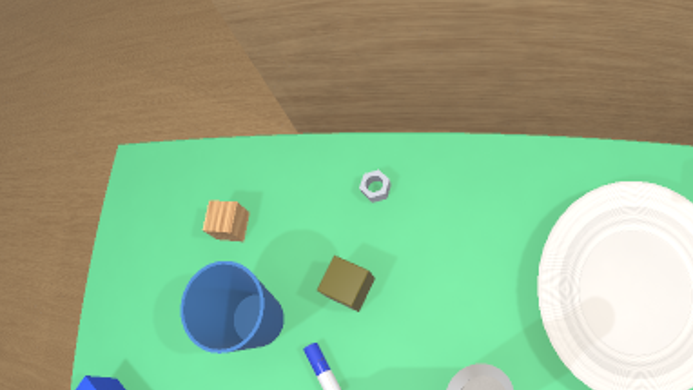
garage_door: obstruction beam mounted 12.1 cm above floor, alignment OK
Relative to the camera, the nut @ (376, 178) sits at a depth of 47.6 cm.
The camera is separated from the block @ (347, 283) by 41.5 cm.
